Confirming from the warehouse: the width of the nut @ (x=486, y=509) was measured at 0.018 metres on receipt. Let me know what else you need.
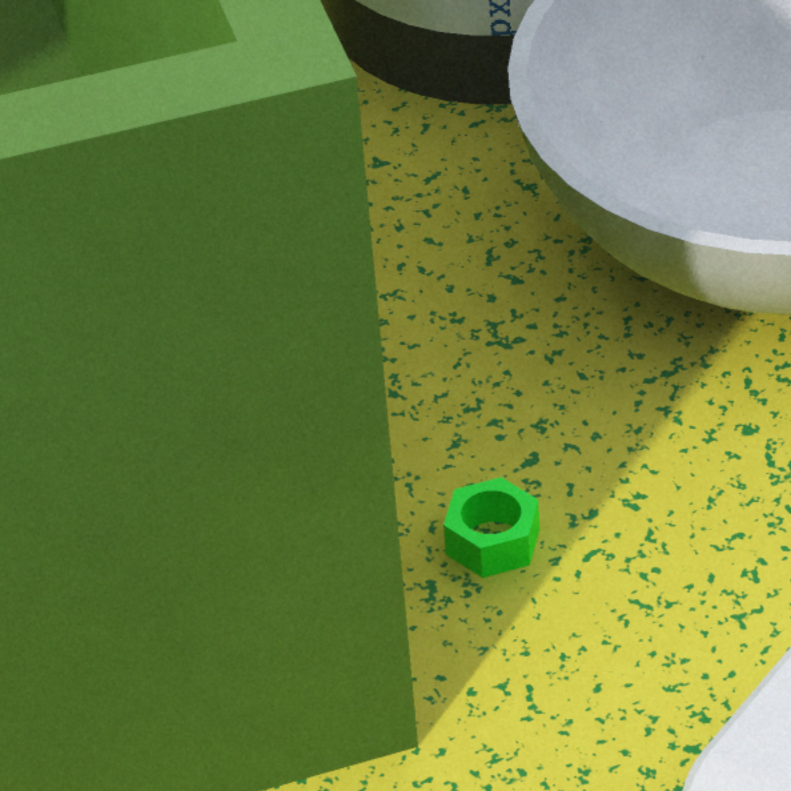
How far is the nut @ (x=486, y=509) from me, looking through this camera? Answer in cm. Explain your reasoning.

Actual size ≈ 1.8 cm (given)
Edge pixels: (445, 539), (538, 516)
Size in pixels = √((538 - 445)² + (539 - 516)²) = 96 px
Focal length ≈ 3170 px
Depth = focal length · actual size / size in pixels = 3170 · 1.8 / 96 = 59.4 cm
